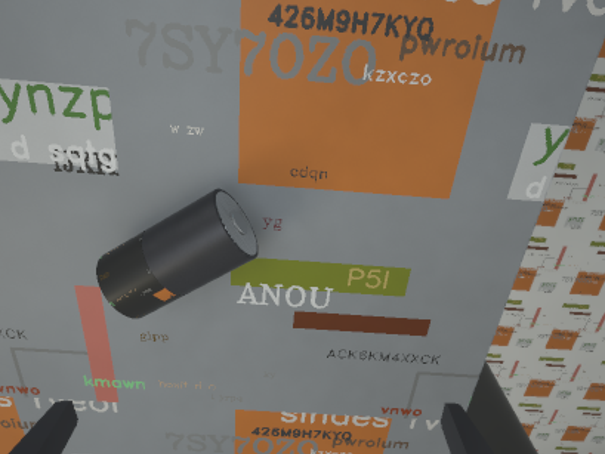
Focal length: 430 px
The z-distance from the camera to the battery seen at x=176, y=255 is 16.9 cm.
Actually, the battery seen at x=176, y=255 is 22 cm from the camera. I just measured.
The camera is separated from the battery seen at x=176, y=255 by 22 cm.
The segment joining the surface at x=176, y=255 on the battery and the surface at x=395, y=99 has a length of 13.9 cm.
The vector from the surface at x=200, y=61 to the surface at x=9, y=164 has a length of 12.4 cm.
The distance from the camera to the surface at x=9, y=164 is 24.3 cm.
